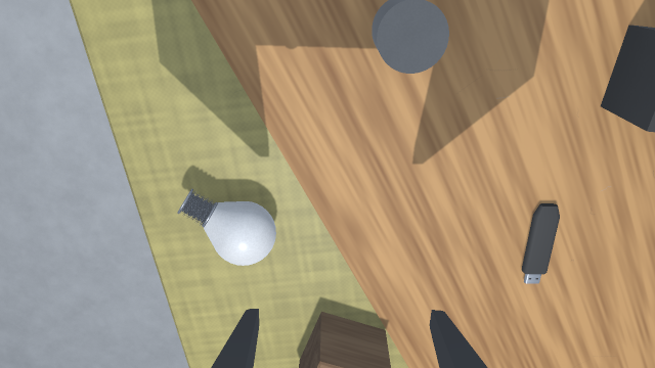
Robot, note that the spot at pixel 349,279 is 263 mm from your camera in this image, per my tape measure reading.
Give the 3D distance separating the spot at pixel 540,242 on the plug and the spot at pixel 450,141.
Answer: 73 mm.
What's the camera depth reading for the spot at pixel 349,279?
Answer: 263 mm.
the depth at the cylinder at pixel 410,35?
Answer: 183 mm.
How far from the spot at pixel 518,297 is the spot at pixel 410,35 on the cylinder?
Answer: 163 mm.
